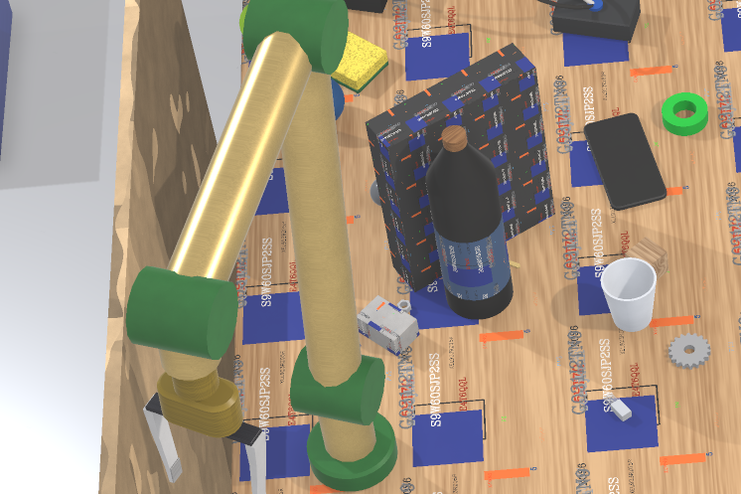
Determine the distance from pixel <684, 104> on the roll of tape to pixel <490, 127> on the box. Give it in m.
Close to 0.39 m.
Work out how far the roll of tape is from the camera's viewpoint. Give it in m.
I'd estimate 4.43 m.
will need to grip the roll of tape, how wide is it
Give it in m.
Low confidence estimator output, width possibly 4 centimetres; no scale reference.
It measures about 0.06 m.
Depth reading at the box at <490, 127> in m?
The depth is 4.15 m.
